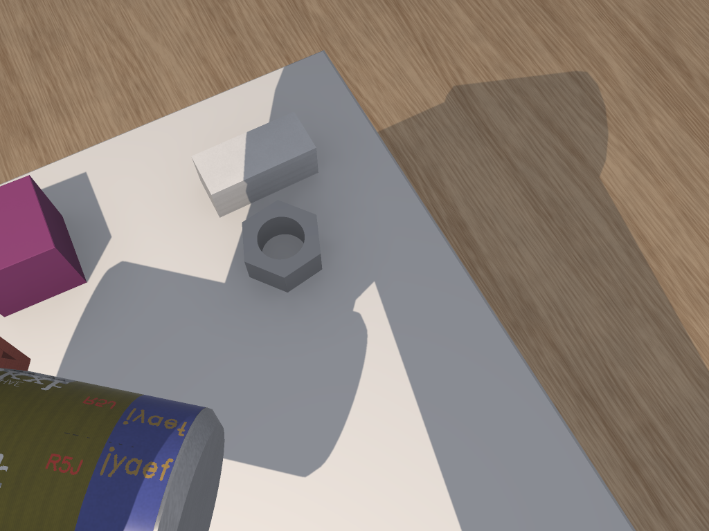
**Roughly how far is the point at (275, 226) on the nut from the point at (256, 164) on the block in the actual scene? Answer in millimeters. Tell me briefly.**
34mm or so.

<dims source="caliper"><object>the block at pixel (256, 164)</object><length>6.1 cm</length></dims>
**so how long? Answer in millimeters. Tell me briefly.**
61mm end to end.

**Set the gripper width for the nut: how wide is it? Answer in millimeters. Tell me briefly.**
38mm

